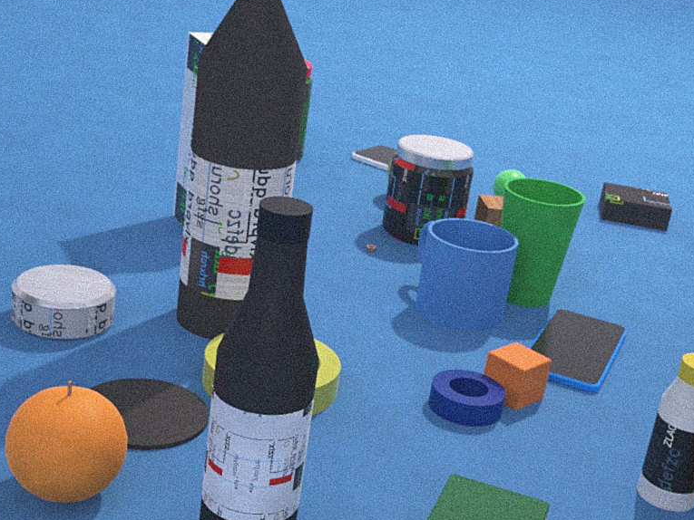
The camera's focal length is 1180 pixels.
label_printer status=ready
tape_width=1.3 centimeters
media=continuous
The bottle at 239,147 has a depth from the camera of 93.5 centimeters.
